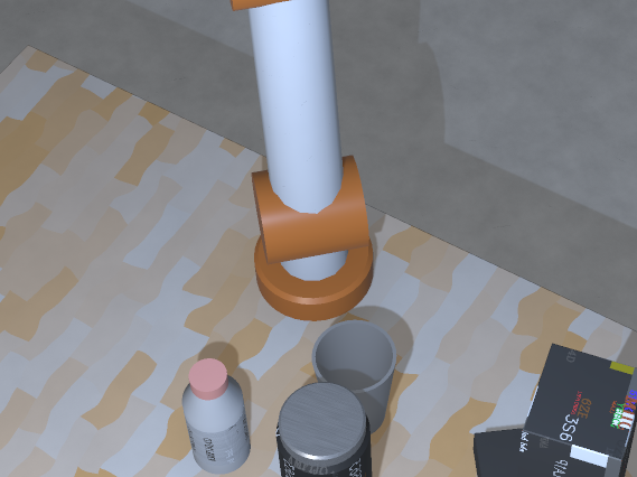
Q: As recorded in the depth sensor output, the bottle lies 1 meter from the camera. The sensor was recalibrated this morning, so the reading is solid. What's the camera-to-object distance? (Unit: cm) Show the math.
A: Depth = 100.0 cm (your figure)
So the depth is 100.0 cm.
